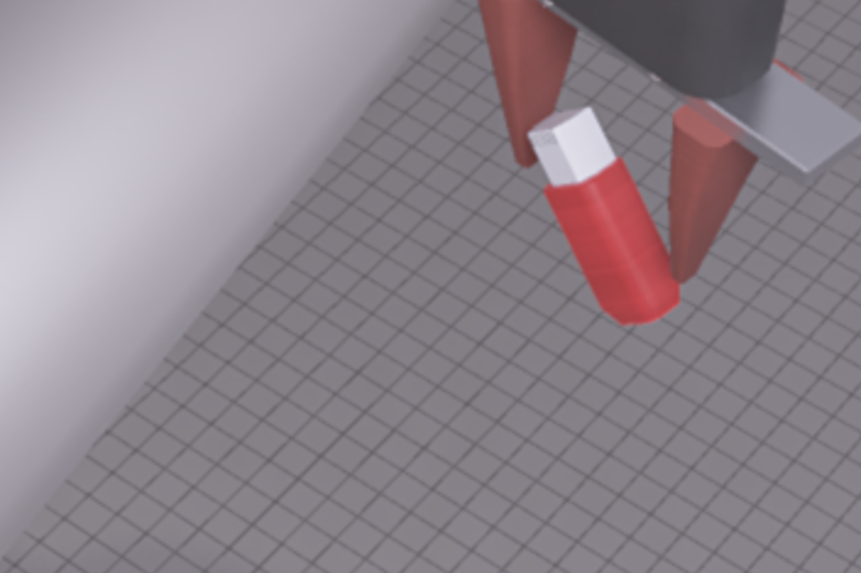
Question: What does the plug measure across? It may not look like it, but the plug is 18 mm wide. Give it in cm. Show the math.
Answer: True size ≈ 1.8 cm (from the question)
Answer: 1.8 cm
